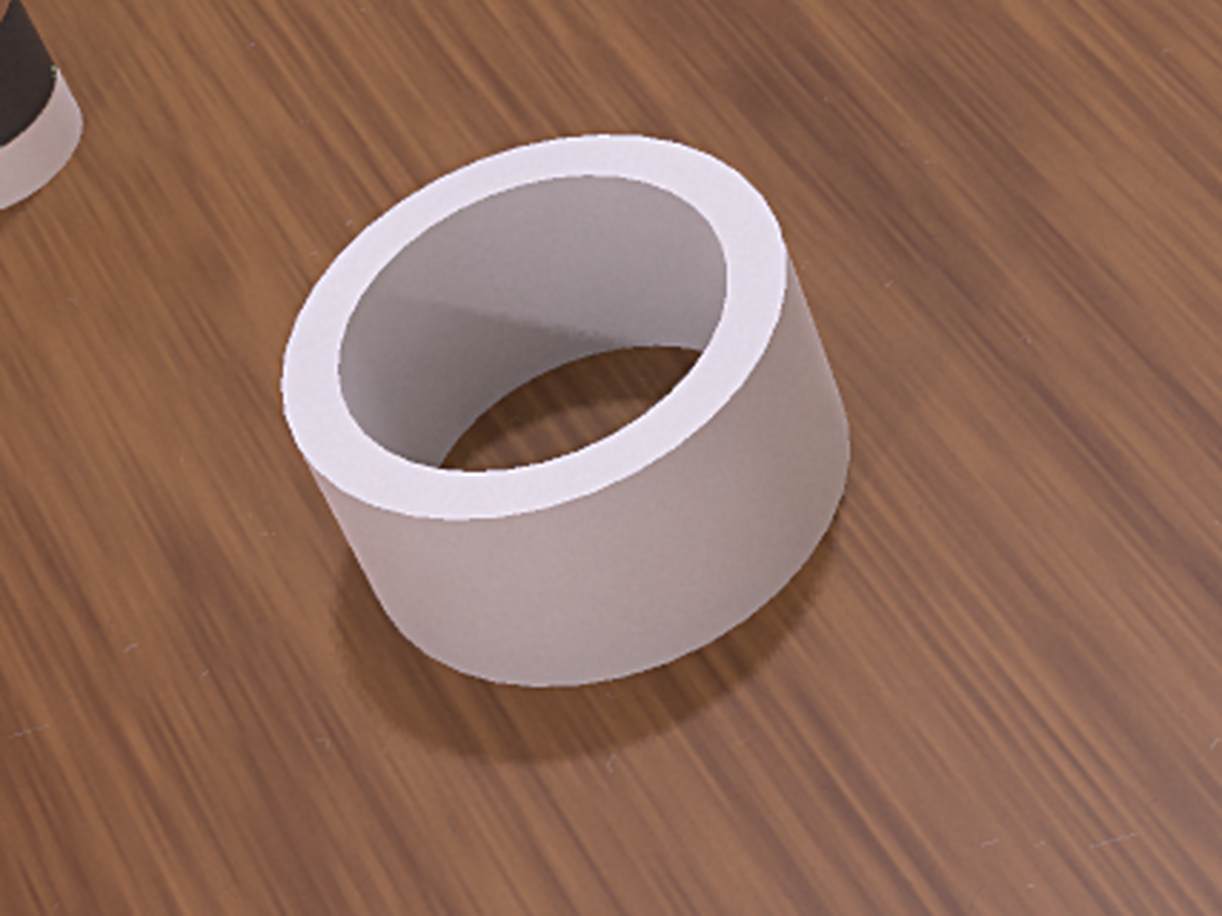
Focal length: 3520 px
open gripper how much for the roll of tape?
Edge to edge, the roll of tape spans 94 mm.
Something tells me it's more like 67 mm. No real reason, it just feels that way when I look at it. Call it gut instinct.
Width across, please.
The physical width of the roll of tape comes out to 94 mm.
